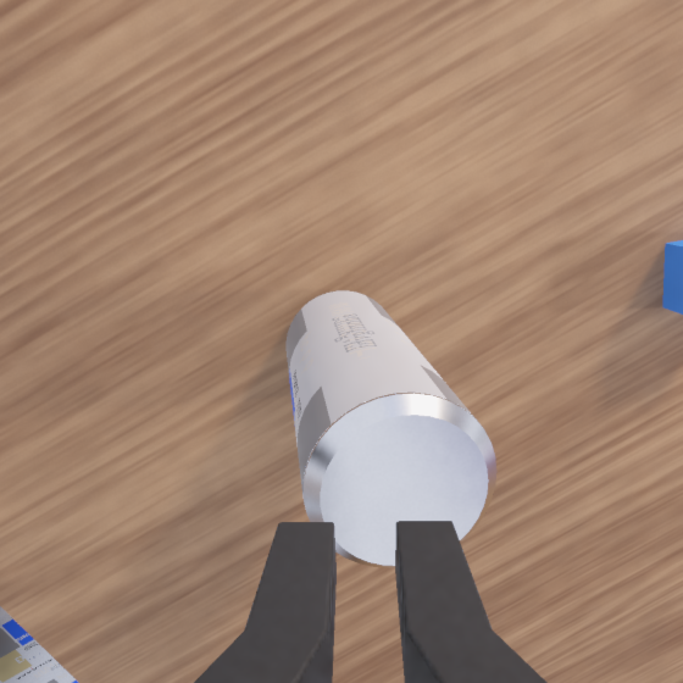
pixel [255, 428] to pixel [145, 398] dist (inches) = 2.2
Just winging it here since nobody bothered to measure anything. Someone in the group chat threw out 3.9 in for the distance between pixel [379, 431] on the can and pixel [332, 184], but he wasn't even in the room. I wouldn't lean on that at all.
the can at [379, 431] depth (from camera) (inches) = 5.5
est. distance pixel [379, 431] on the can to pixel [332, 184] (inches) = 5.7
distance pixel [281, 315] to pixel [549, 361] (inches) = 5.6
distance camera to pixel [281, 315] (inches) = 10.5
